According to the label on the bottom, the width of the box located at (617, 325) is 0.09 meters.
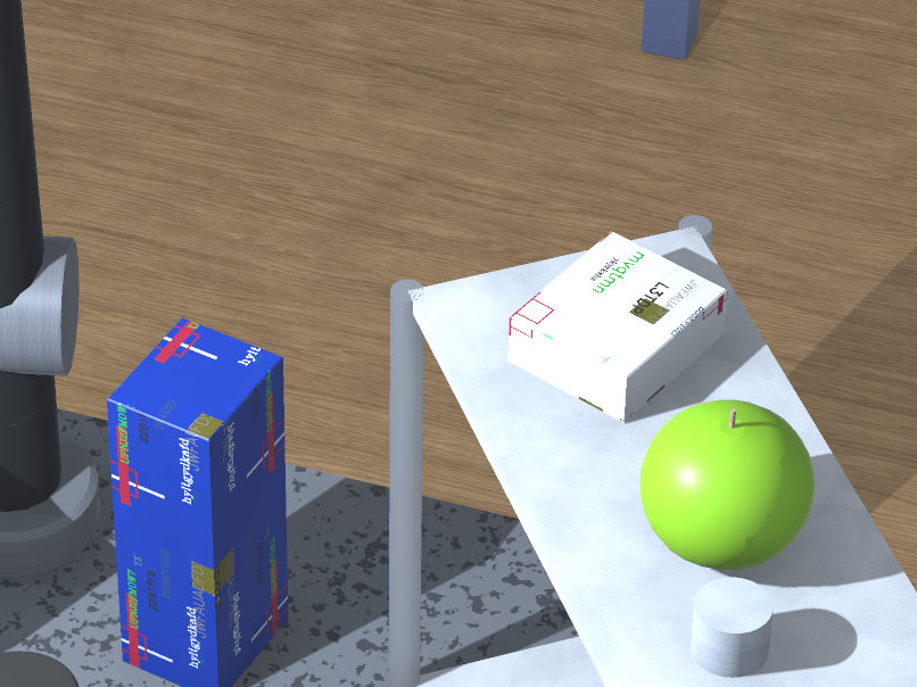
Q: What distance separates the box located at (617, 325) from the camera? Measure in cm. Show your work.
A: True size = 9.0 cm (from the question)
Edge pixels: (550, 384), (681, 267)
Size in pixels = sqrt((681 - 550)**2 + (384 - 267)**2) = 176 px
Focal length ~ 4140 px
Distance = focal length * true size / size in pixels = 4140 * 9.0 / 176 = 211.7 cm
